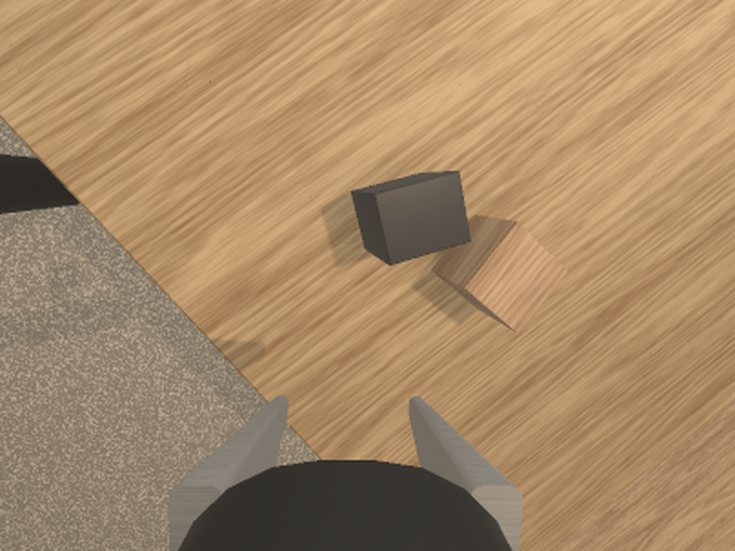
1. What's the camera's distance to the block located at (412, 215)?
The camera is 23.8 cm from the block located at (412, 215).
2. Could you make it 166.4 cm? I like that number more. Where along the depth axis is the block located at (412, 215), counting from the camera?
The depth is 23.8 cm.
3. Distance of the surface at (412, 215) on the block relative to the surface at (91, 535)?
Roughly 160.6 cm in a straight line.
